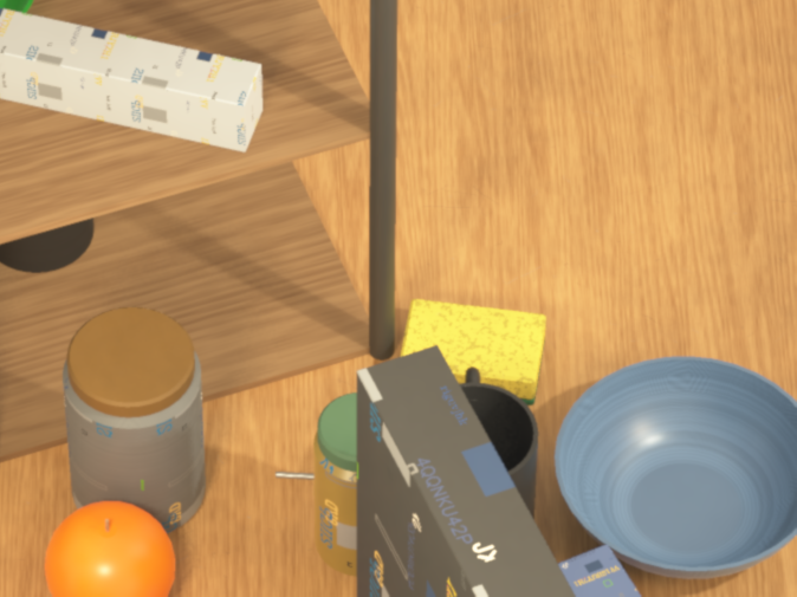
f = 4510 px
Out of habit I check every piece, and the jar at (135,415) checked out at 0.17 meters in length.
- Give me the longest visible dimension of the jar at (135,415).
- 0.17 meters.
